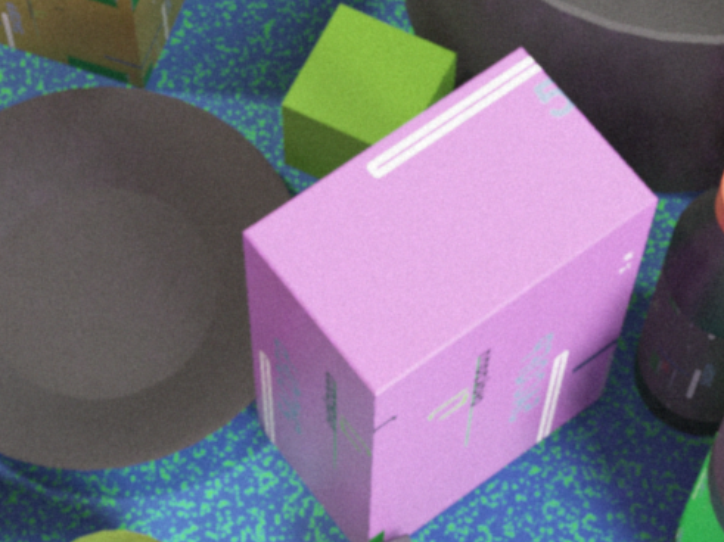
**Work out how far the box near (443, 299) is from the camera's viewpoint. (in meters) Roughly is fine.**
roughly 0.67 m

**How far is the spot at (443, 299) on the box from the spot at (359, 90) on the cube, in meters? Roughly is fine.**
roughly 0.17 m

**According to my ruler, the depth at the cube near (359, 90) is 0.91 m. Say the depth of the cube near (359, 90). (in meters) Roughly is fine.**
0.91 m

